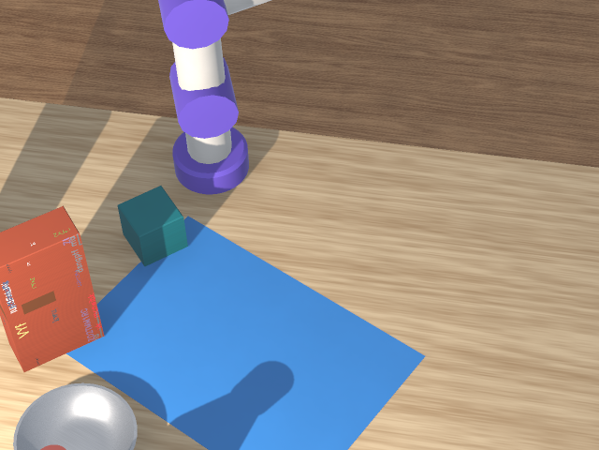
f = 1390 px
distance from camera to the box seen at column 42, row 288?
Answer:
133 cm, roughly.
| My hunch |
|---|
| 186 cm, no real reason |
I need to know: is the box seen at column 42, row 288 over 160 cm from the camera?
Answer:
nope
